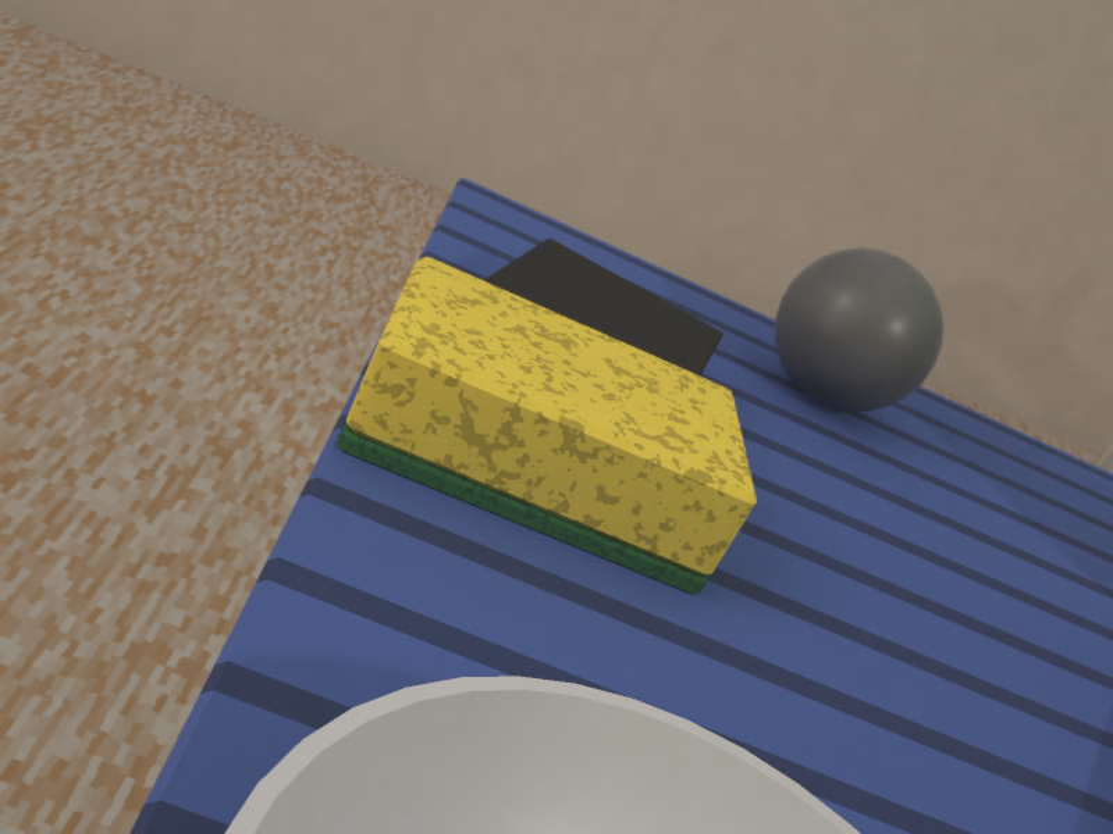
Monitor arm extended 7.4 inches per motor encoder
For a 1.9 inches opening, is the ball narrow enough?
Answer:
no
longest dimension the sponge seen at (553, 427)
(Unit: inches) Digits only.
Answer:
4
